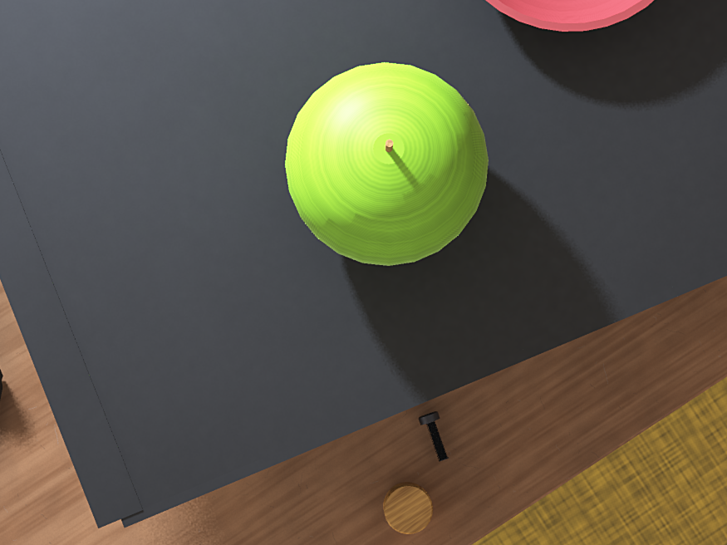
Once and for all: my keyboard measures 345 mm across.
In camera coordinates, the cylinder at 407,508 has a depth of 967 mm.
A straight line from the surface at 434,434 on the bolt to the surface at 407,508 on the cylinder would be 58 mm long.
